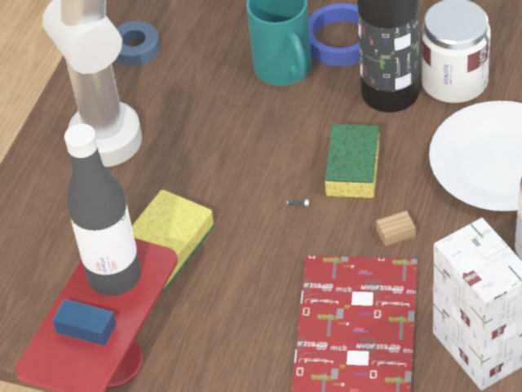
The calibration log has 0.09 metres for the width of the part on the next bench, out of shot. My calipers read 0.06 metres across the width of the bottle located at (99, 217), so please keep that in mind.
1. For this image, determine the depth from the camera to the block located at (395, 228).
1.89 metres
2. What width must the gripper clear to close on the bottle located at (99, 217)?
0.06 metres
